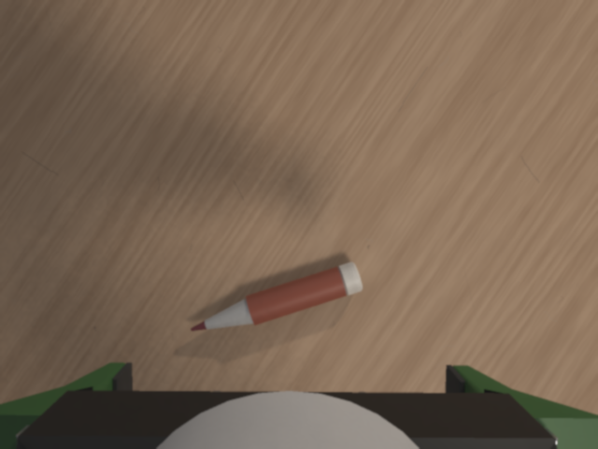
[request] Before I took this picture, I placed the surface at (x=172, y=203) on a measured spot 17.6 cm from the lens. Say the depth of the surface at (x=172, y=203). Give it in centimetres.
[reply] 17.6 cm.
